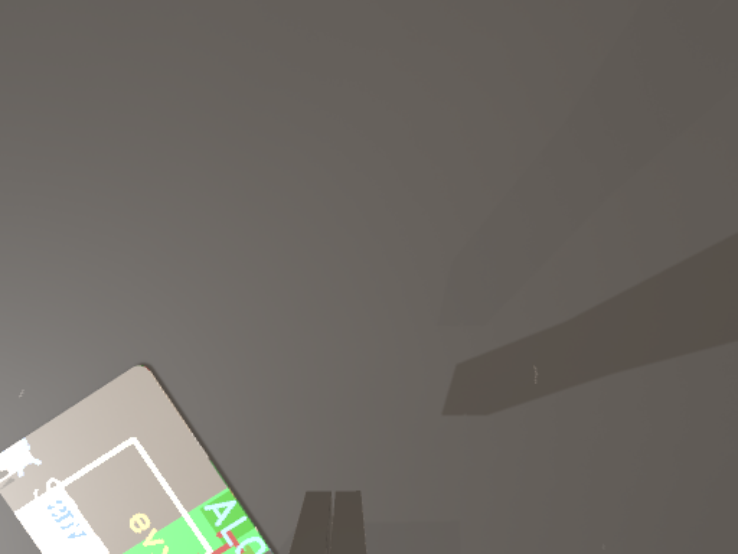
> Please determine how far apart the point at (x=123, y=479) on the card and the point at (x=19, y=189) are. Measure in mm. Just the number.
83
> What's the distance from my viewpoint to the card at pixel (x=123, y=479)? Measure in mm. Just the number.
167
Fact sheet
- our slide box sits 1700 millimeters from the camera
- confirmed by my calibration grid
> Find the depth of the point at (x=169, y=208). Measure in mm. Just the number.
162
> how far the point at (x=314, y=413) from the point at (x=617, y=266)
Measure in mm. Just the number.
90
